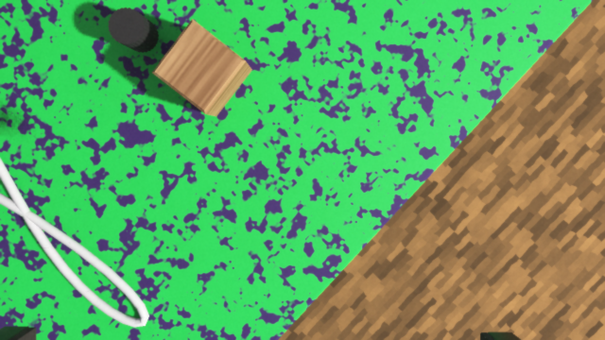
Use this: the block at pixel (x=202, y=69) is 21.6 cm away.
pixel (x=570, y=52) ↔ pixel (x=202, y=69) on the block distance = 84.5 cm
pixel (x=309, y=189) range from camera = 25.3 cm
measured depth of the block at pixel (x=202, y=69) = 21.6 cm
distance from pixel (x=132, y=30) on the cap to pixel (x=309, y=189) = 12.1 cm
